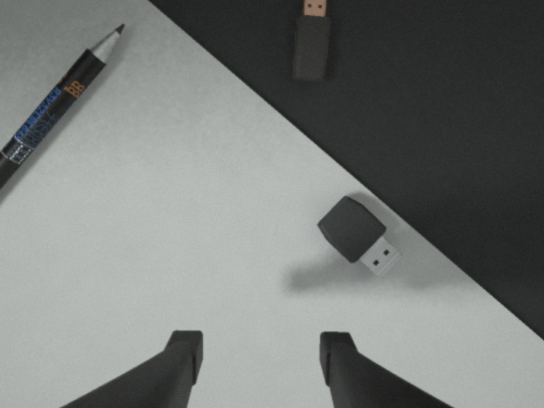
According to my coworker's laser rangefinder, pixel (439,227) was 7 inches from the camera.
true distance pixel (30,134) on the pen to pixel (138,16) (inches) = 2.2
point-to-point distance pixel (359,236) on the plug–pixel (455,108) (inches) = 2.4
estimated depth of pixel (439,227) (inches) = 7
